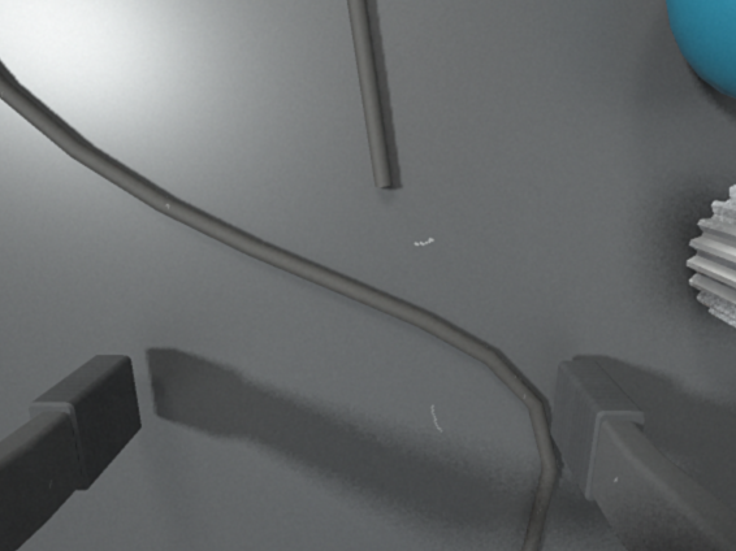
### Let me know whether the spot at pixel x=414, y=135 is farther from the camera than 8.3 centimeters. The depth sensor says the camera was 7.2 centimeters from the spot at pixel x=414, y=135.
No

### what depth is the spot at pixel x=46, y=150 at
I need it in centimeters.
7.7 centimeters

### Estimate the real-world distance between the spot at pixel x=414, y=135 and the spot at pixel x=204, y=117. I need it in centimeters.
3.2 centimeters

